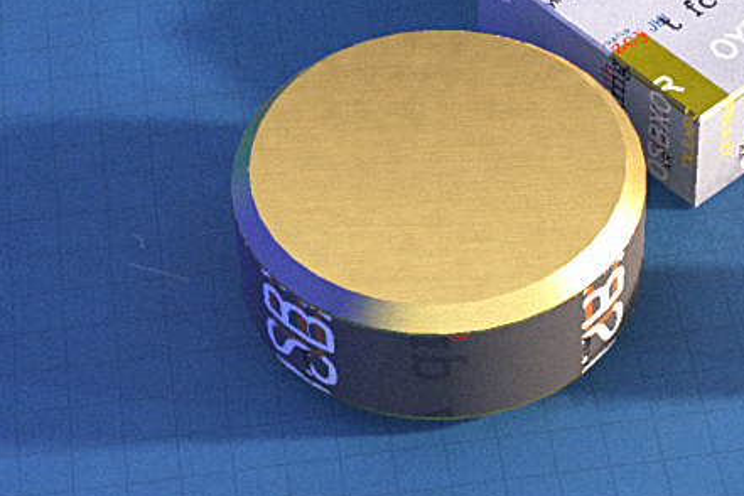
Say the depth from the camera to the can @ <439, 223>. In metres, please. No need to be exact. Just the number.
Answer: 0.56
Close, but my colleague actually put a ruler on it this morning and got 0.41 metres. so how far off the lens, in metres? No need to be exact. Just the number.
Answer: 0.41
